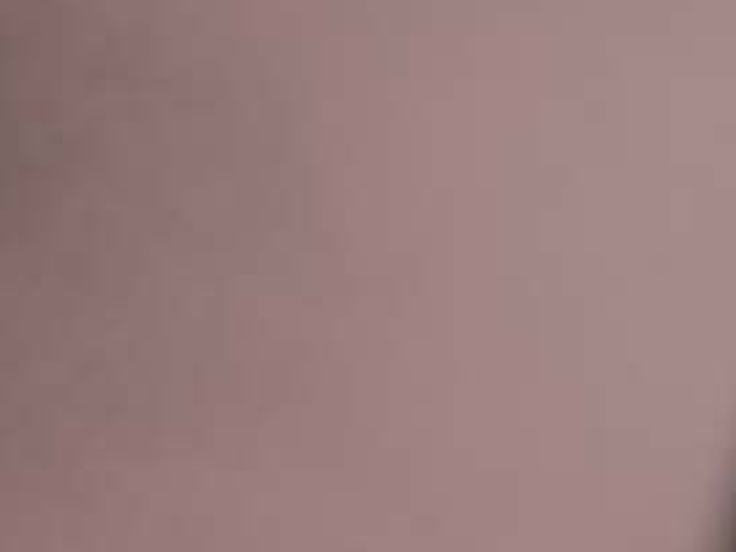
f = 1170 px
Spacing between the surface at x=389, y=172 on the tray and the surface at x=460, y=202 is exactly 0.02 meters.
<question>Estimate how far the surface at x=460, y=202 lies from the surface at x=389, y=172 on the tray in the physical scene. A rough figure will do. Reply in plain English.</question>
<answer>A straight line from the surface at x=389, y=172 on the tray to the surface at x=460, y=202 would be 0.02 meters long.</answer>
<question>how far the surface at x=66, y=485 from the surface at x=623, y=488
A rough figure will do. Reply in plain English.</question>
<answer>Between the surface at x=66, y=485 and the surface at x=623, y=488, the distance is 0.15 meters.</answer>
